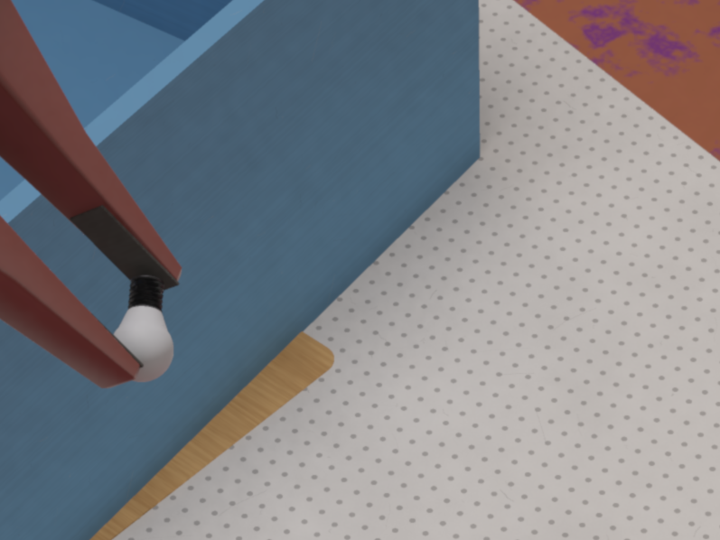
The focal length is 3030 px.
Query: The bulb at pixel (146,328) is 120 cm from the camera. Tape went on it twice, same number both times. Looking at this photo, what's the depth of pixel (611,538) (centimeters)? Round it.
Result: About 168 cm.
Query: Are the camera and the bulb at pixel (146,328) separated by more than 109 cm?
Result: Yes.
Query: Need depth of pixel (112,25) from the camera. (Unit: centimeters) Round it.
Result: About 201 cm.
